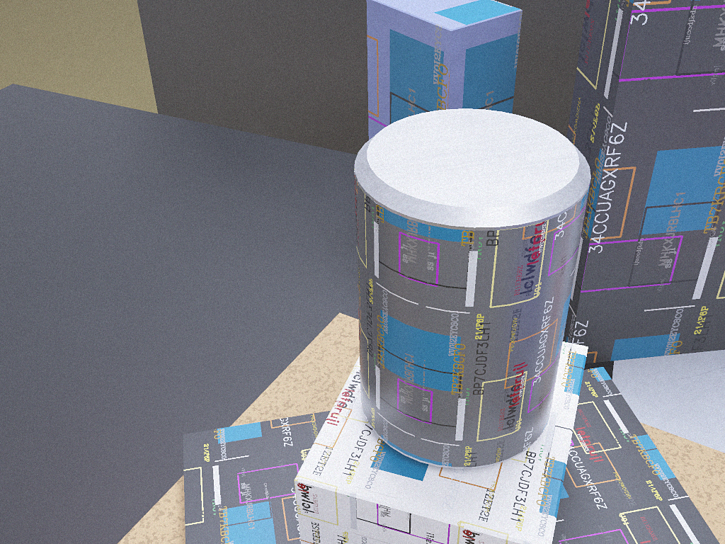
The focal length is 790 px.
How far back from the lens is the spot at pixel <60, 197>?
73.6 cm
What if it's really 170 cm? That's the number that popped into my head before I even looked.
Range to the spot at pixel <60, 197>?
73.6 cm
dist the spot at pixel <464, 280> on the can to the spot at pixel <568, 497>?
17.6 cm
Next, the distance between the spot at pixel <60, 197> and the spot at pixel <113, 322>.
20.8 cm
